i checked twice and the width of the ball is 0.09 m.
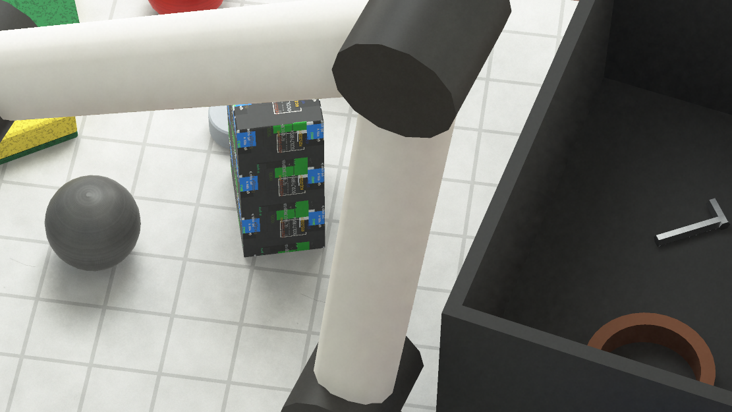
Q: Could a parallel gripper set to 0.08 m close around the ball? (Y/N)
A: N.
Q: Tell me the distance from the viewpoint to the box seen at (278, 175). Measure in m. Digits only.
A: 2.28
